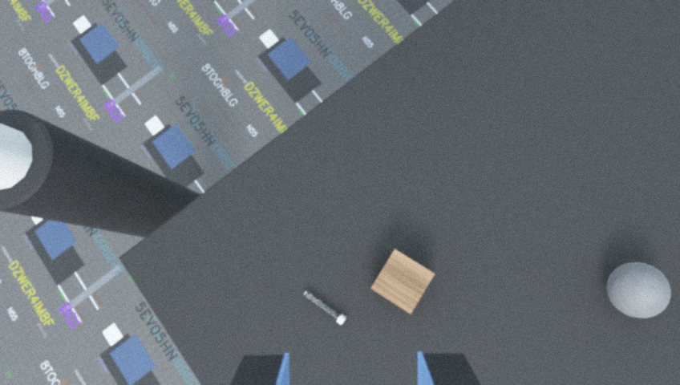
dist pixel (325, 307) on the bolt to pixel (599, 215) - 229 millimeters
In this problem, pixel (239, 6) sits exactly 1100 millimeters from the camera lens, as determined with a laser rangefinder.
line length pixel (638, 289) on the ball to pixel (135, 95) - 1037 millimeters
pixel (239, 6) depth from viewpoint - 1100 millimeters
